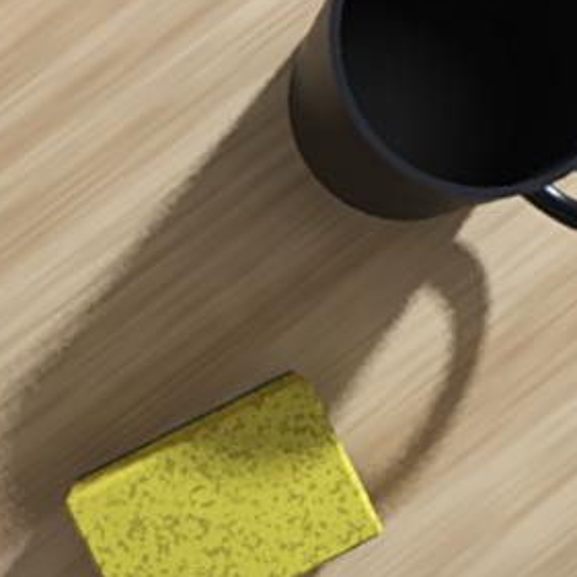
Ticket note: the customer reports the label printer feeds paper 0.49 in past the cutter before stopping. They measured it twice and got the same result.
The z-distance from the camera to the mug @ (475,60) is 11.7 in.
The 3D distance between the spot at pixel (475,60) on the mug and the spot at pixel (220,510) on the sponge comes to 7.4 in.
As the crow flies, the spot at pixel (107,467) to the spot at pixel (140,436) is 0.7 in.
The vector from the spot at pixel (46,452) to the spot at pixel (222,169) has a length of 4.9 in.
